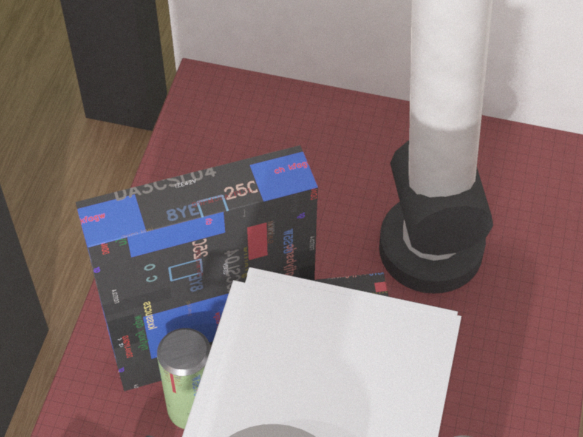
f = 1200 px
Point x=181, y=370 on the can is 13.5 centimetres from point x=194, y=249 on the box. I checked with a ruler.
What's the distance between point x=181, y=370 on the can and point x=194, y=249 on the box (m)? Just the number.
0.135
